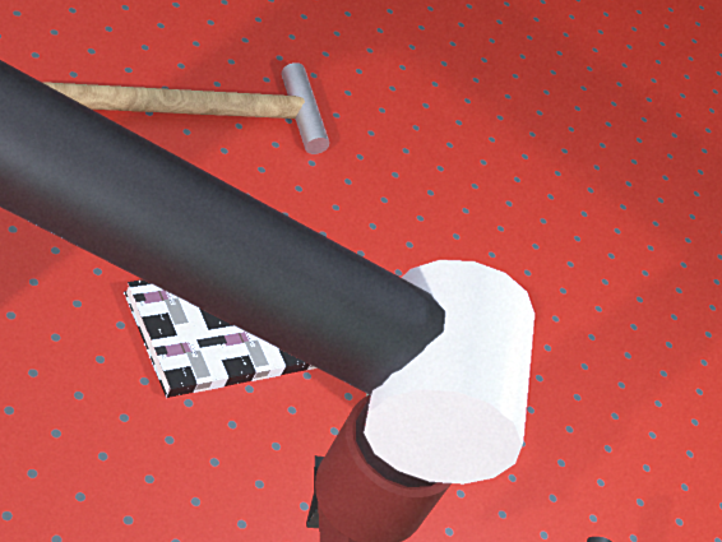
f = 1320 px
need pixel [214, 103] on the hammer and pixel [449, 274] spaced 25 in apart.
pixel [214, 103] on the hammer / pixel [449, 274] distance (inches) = 29.1
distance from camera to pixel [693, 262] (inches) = 60.5
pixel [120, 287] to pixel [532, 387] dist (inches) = 16.6
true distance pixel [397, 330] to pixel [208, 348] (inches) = 22.2
